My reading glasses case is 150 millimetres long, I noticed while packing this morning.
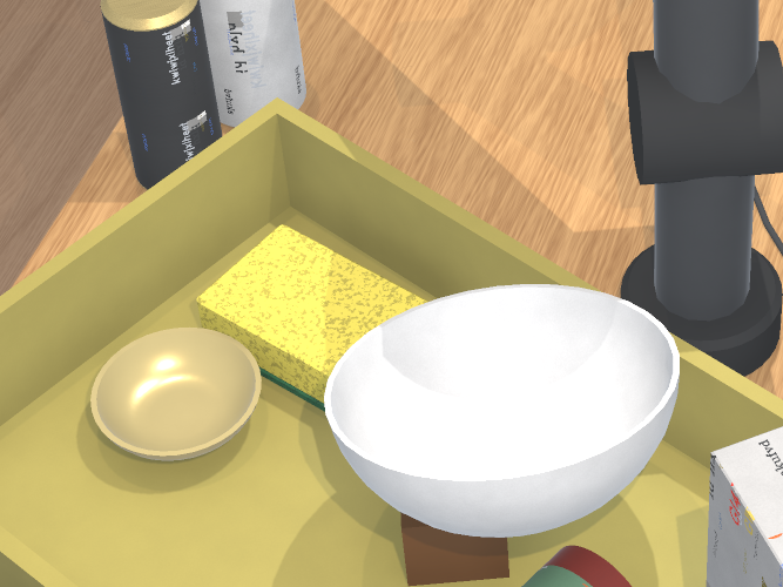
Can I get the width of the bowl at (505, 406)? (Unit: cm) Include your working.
Depth ≈ 104.5 cm
Edges: (325, 410), (672, 410)
Span in the image = 672 − 325 = 347 px
Focal length ≈ 2280 px
Real span = depth × span in the image / focal length = 104.5 × 347 / 2280 = 15.9 cm
